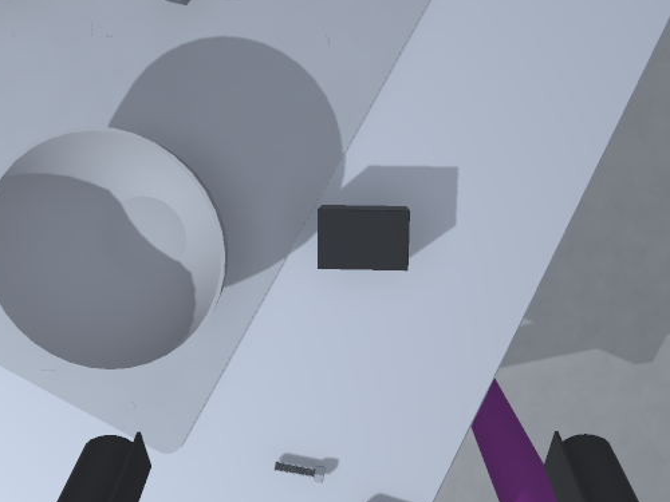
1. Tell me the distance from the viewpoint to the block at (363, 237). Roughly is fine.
0.38 metres
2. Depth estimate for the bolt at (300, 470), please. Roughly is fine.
0.45 metres
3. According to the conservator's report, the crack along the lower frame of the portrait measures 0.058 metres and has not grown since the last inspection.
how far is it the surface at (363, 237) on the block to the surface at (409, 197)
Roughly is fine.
0.06 metres
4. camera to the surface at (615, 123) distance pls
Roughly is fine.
0.39 metres
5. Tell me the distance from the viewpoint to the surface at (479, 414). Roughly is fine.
0.98 metres
